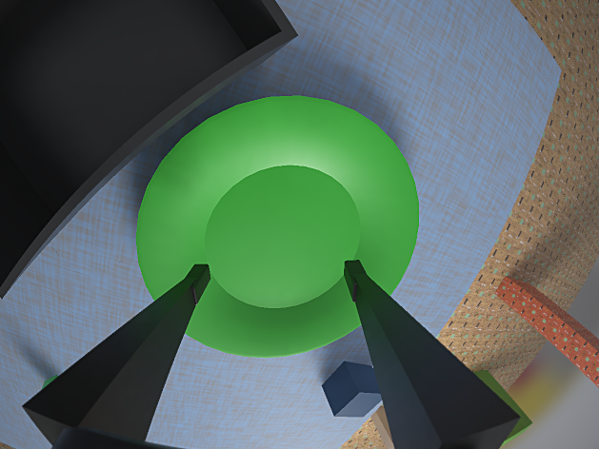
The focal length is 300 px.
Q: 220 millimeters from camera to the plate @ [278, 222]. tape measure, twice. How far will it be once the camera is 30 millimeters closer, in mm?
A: 190 millimeters
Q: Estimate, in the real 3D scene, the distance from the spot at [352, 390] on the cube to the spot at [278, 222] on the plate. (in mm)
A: 204 millimeters
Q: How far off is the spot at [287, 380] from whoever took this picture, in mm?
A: 308 millimeters
